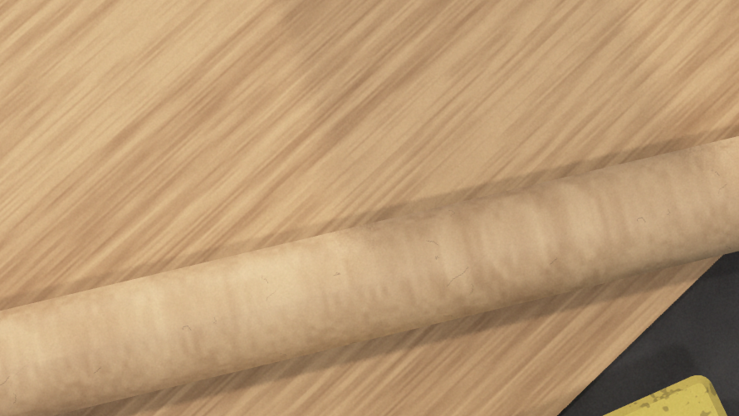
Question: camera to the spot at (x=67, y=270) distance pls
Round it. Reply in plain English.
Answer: 45 centimetres from the camera.

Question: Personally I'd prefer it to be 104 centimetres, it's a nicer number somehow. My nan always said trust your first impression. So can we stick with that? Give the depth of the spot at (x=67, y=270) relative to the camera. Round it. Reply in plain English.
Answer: About 45 centimetres from the camera.

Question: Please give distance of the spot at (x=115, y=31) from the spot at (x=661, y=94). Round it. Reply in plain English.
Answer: 13 centimetres or so.

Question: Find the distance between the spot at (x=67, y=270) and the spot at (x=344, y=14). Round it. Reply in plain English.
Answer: It comes to 9 centimetres.

